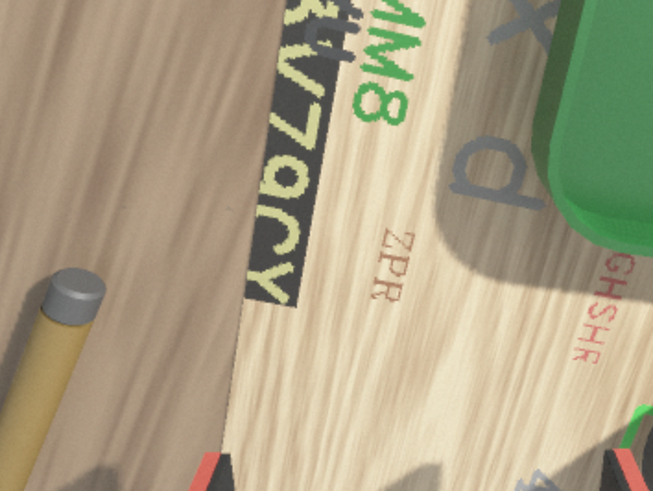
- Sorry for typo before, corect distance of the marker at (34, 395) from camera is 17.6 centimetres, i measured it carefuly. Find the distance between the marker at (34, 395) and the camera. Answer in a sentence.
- The depth of the marker at (34, 395) is 17.6 centimetres.
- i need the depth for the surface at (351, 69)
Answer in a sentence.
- Along the camera's viewing axis, the surface at (351, 69) is 14.7 centimetres out.
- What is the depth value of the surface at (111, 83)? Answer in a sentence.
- Along the camera's viewing axis, the surface at (111, 83) is 15.5 centimetres out.
